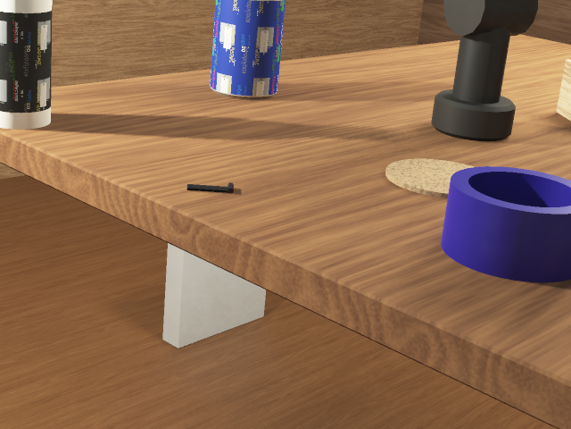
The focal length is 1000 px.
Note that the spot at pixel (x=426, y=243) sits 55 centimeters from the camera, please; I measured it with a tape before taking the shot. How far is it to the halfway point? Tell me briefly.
It works out to 27.5 centimeters.
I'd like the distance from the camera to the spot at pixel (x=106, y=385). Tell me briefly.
The camera is 166.5 centimeters from the spot at pixel (x=106, y=385).
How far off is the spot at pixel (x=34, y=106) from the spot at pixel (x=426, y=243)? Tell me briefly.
It comes to 29.9 centimeters.
